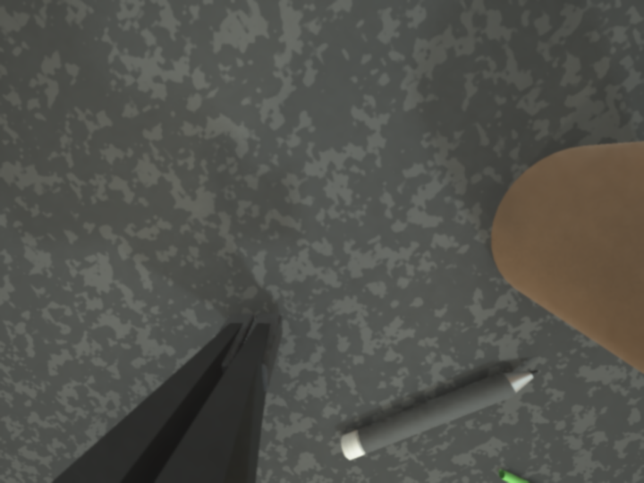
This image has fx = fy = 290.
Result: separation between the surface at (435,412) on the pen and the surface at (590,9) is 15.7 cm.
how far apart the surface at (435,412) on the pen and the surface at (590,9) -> 15.7 cm
